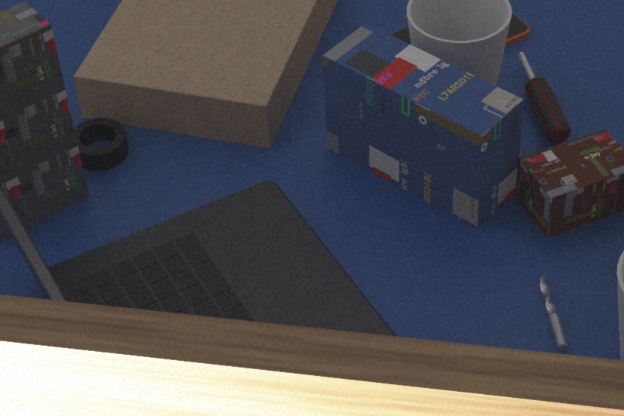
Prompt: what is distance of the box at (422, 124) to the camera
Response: 112.6 cm

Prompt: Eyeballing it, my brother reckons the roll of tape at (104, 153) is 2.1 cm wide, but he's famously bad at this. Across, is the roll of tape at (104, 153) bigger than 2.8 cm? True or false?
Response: True

